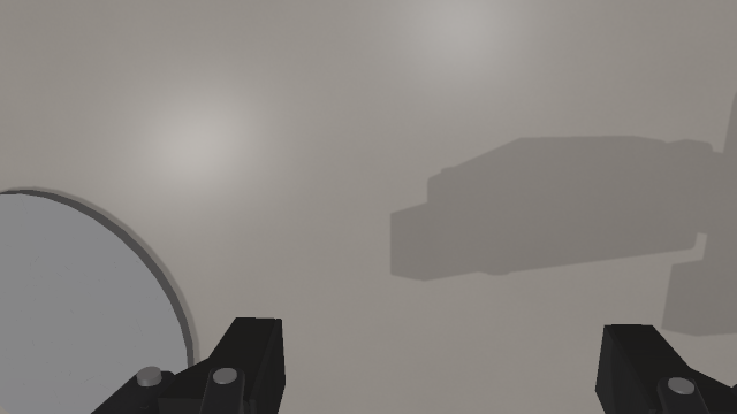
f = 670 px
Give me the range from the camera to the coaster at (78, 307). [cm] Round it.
22 cm
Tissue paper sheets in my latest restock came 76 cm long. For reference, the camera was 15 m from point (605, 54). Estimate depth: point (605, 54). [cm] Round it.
15 m can't be right. It looks like about 15 cm.
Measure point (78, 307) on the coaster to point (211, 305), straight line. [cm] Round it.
5 cm
